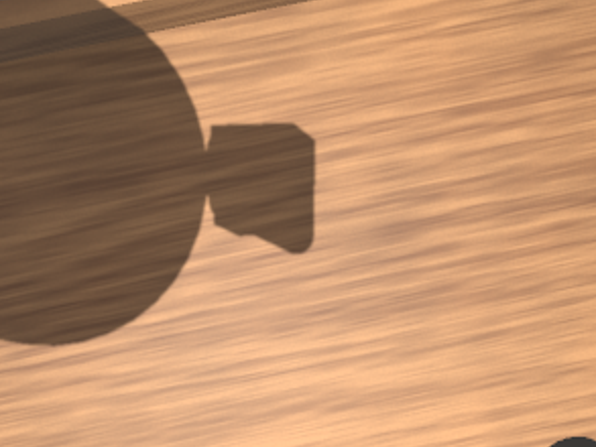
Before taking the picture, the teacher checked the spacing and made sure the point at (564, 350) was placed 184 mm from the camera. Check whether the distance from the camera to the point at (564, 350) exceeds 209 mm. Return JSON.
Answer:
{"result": false}
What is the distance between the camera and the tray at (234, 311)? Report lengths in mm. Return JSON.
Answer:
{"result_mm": 160}
